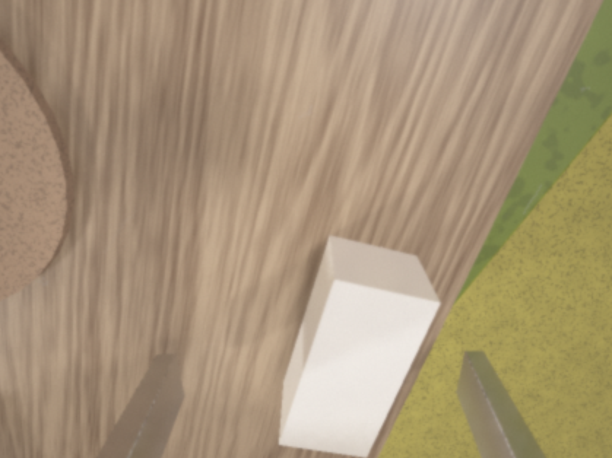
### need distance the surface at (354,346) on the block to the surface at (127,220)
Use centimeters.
~7.5 centimeters

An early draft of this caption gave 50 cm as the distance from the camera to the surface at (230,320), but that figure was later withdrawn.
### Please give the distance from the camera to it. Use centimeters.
13.5 centimeters.

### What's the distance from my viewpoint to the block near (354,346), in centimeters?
It's 10.7 centimeters away.

